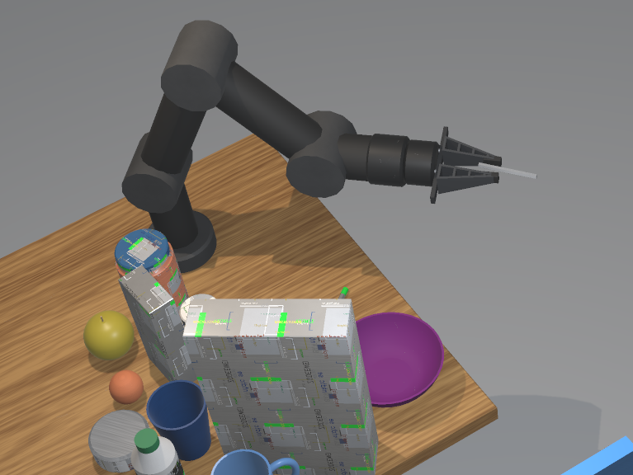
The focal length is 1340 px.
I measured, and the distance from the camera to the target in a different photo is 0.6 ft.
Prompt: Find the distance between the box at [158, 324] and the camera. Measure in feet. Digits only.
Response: 5.8

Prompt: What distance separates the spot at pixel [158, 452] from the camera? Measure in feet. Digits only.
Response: 5.5

